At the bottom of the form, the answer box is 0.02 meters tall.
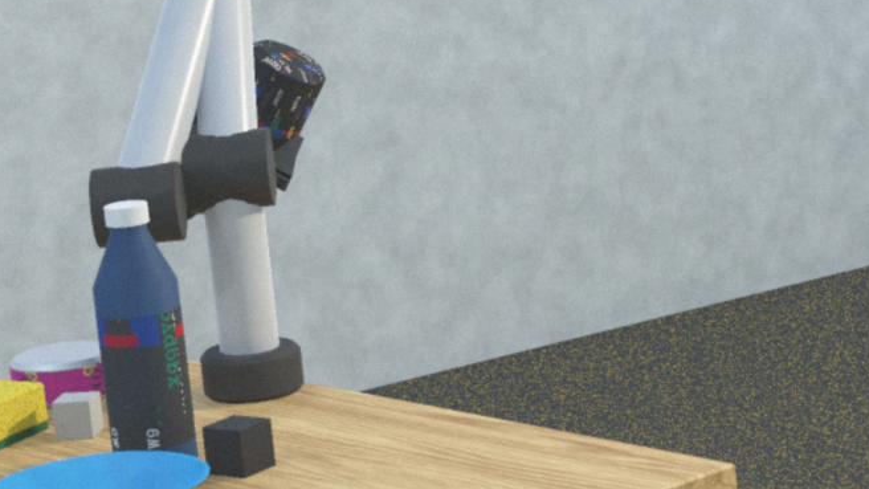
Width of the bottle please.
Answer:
about 0.06 meters
